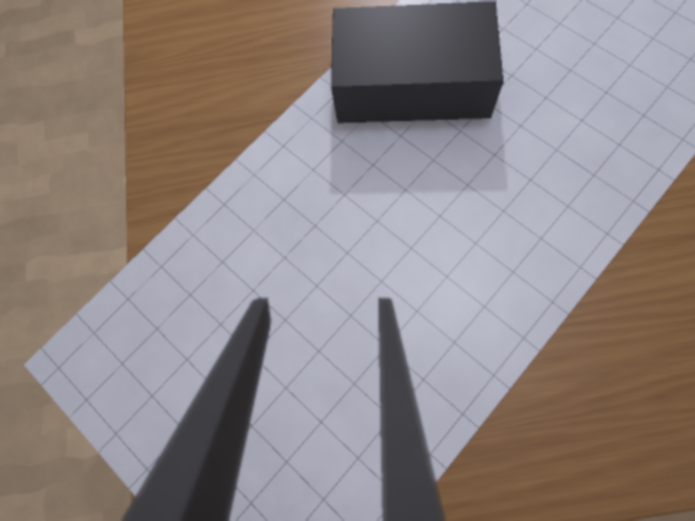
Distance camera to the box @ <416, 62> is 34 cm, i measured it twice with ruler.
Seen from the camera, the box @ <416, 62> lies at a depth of 34 cm.
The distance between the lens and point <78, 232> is 121 cm.
